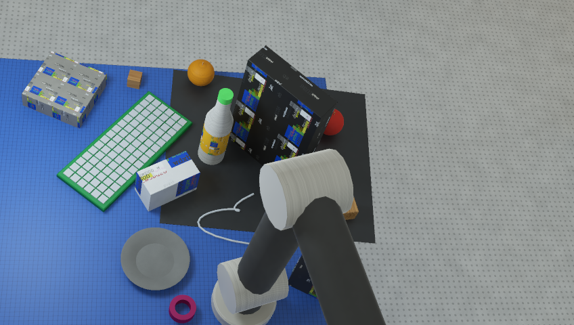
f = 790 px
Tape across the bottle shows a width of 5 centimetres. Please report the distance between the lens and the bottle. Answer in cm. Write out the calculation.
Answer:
Real size = 5.0 cm (given)
Edges: (205, 123), (231, 129)
Size in the image = √((231 − 205)² + (129 − 123)²) = 27 px
Distance = focal length × real size / size in the image = 790 × 5.0 / 27 = 146.3 cm
